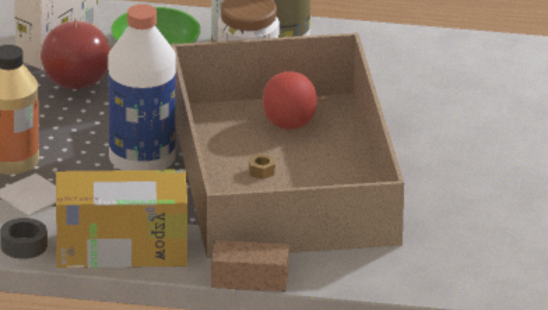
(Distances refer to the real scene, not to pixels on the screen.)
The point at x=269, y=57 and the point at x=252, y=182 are 0.17 m apart.
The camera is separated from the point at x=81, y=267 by 4.98 m.
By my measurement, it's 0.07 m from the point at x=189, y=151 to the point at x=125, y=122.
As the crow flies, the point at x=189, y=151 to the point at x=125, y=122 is 0.07 m.
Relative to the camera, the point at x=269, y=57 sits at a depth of 4.98 m.
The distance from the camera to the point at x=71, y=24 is 5 m.
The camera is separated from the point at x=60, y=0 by 5.04 m.
